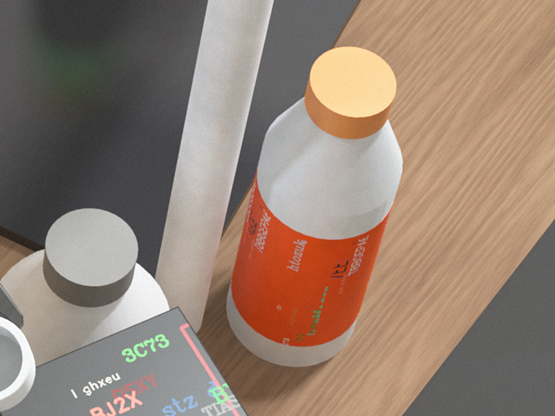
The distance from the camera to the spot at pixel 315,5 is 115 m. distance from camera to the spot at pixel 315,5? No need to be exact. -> Roughly 115 centimeters. The 115 m figure must have the wrong number or unit.
